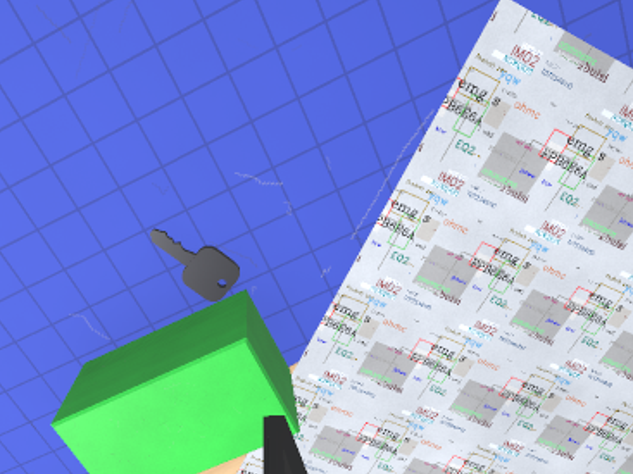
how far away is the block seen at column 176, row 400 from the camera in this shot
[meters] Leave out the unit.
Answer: 0.175
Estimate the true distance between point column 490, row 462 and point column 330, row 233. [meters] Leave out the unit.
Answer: 0.151
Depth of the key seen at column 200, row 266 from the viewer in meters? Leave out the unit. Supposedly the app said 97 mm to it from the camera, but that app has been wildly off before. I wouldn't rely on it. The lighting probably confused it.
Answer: 0.204
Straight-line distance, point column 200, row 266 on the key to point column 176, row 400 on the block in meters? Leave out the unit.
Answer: 0.056
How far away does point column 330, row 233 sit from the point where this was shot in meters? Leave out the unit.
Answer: 0.211
